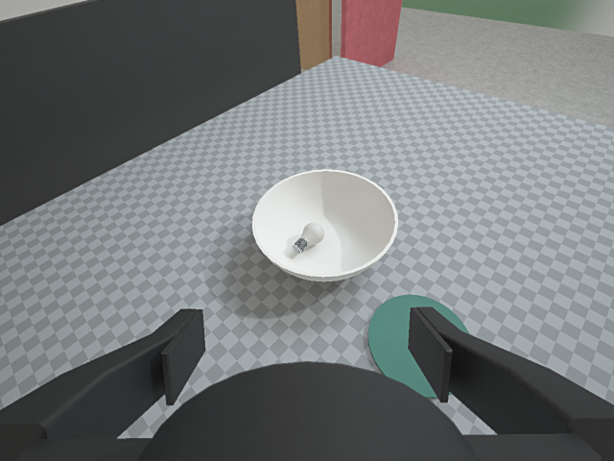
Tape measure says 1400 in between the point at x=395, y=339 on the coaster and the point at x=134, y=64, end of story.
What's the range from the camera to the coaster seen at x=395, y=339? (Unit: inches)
about 10.7 in

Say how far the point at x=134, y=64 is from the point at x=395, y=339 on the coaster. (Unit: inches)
Roughly 25.5 in. The 1400 in figure must have the wrong number or unit.

